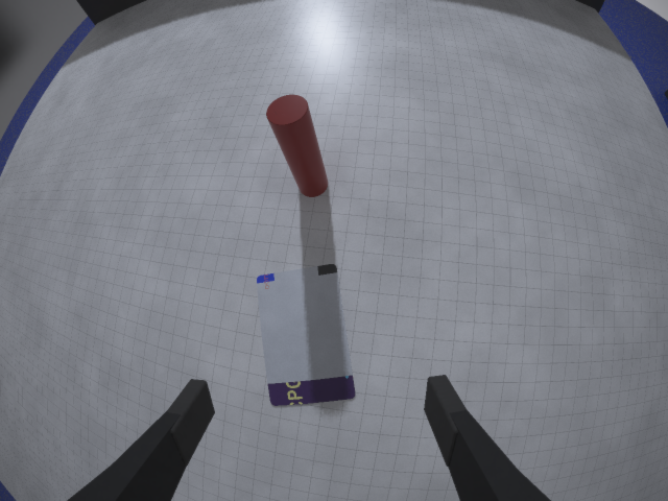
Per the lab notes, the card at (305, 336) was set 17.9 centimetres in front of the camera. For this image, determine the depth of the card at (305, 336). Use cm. 17.9
